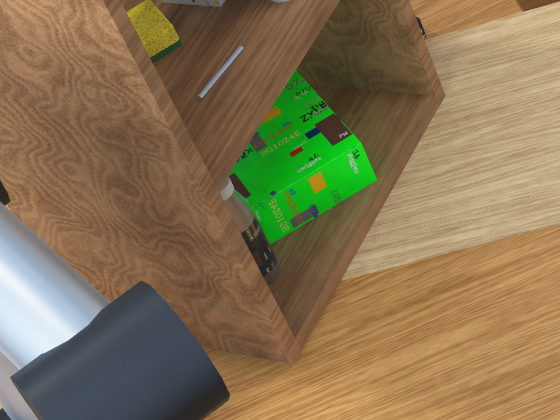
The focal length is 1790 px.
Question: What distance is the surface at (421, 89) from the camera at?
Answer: 2 meters

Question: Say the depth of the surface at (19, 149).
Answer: 1.74 meters

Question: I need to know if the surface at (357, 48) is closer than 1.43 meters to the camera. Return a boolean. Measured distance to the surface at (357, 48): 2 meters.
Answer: False

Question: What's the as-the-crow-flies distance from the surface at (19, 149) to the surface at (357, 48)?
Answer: 0.45 meters

